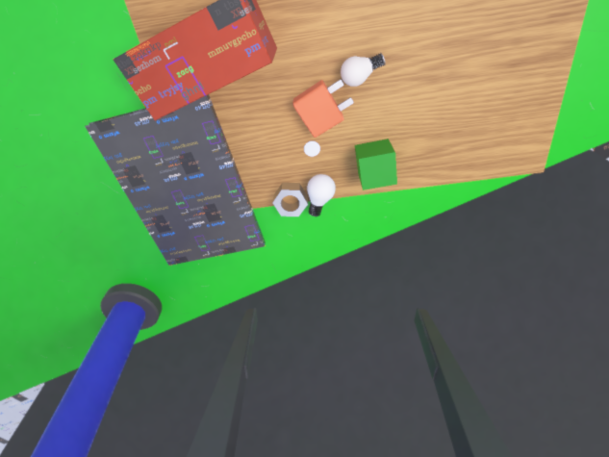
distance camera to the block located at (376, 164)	41 centimeters.
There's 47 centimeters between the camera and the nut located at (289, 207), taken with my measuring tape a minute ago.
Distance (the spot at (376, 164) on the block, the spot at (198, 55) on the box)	21 centimeters.
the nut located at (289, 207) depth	47 centimeters.
